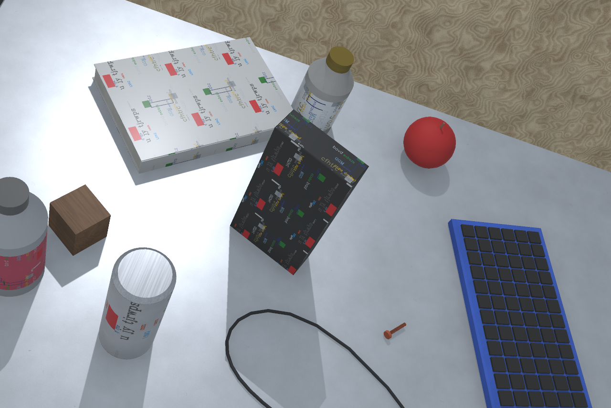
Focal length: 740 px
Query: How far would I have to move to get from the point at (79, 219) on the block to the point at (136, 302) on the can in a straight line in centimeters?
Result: Around 15.9 cm
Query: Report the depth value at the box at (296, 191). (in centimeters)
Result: Around 72.3 cm
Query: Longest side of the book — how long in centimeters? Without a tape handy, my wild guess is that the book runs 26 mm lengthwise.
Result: Around 20.9 cm
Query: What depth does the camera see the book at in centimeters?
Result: Around 87.3 cm
